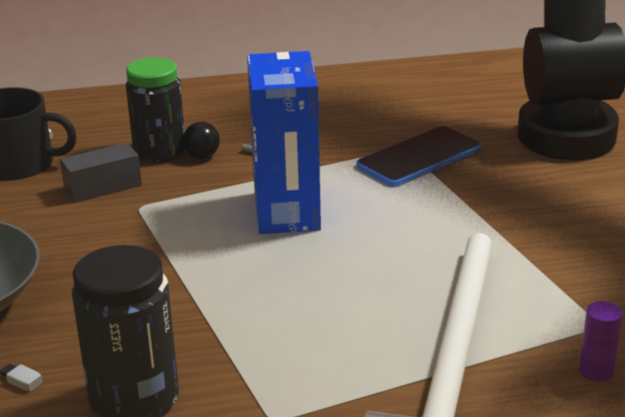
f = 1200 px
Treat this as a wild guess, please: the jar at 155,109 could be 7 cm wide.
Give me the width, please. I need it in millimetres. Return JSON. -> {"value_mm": 60}
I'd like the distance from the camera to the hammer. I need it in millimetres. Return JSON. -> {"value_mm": 988}
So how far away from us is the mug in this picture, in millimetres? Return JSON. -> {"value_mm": 1330}
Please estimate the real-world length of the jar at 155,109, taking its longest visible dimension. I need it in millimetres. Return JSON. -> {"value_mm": 119}
